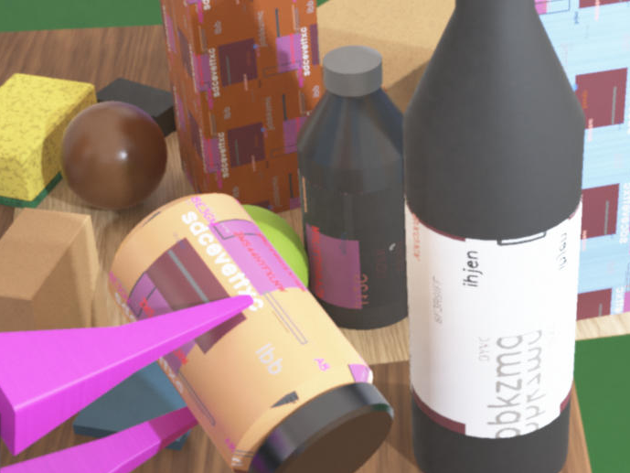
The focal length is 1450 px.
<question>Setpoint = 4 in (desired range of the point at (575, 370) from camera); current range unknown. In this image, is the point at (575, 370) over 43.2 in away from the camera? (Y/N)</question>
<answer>Y</answer>
